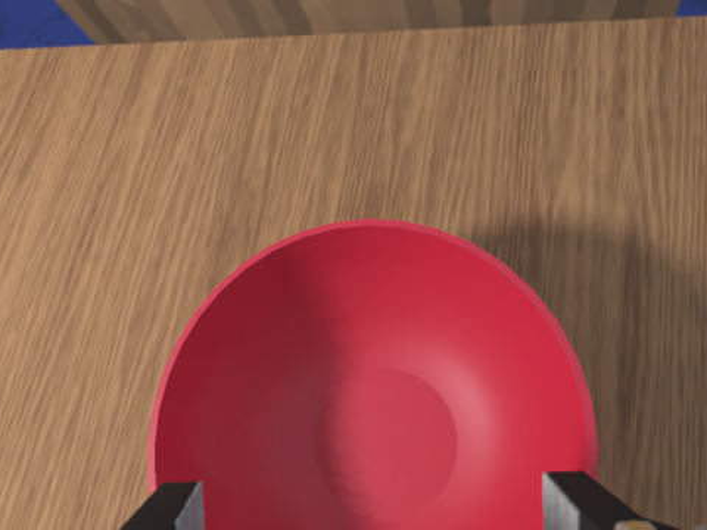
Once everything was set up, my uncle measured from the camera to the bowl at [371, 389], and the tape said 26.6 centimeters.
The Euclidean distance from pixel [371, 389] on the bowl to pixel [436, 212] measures 9.2 centimeters.
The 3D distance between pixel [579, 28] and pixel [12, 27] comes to 180.1 centimeters.
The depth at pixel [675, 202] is 26.5 centimeters.
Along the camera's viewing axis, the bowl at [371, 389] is 26.6 centimeters out.
